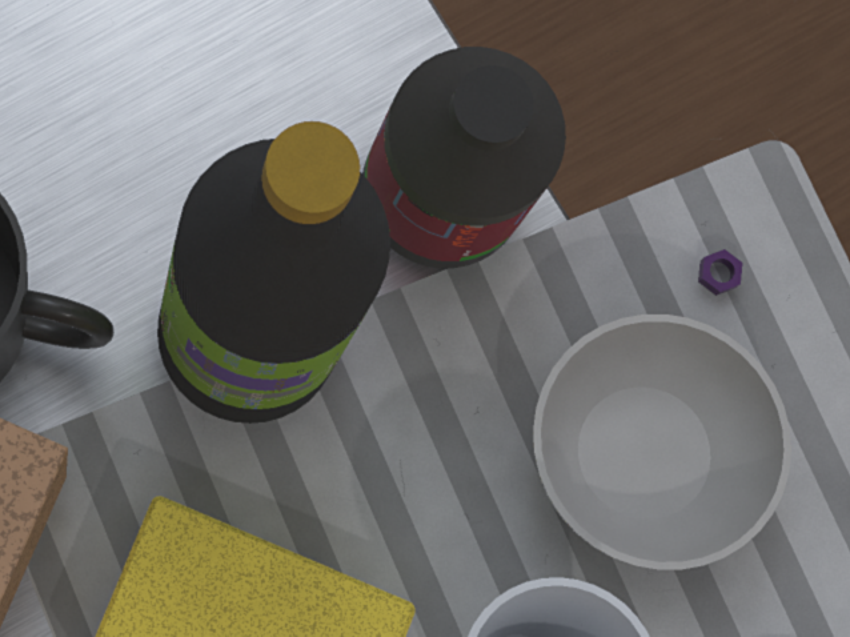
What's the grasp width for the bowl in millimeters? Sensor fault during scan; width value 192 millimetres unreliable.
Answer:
101 millimetres.
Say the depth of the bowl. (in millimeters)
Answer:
1191 millimetres.
